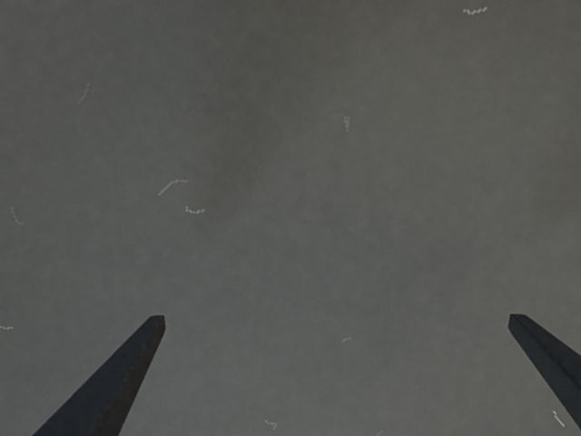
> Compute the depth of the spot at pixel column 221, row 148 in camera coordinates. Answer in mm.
132 millimetres
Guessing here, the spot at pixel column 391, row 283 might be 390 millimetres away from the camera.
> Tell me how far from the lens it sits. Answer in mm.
145 millimetres
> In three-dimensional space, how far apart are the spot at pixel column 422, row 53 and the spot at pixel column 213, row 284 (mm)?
89 millimetres
